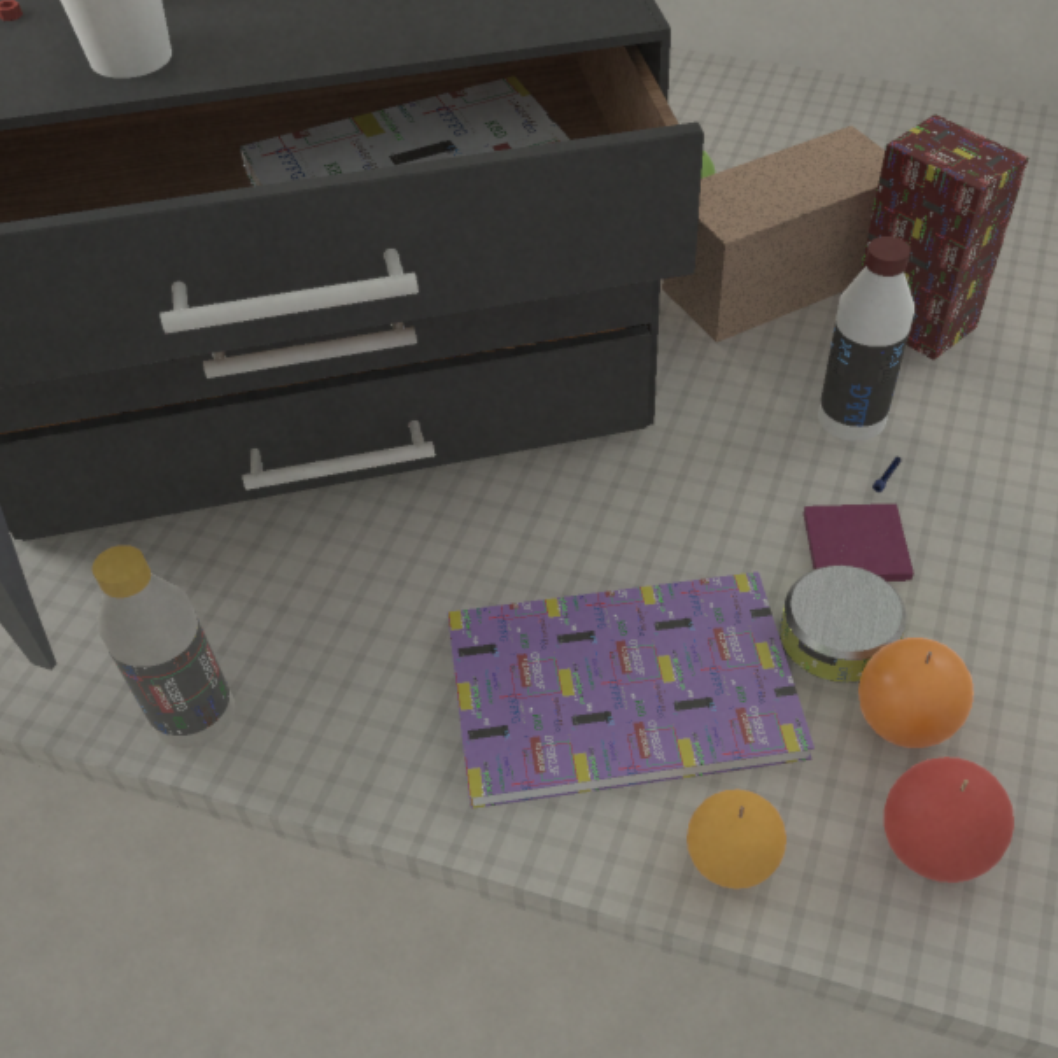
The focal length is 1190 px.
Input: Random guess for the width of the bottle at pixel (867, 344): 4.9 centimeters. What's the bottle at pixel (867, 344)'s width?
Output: I'd put it at 5.4 centimeters.
